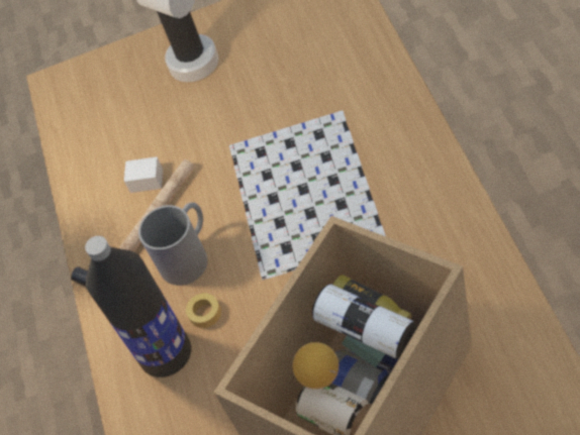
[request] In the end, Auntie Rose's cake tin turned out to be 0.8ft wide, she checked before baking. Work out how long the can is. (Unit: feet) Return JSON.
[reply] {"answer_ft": 0.4}
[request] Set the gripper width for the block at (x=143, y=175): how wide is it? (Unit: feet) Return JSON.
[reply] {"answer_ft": 0.2}
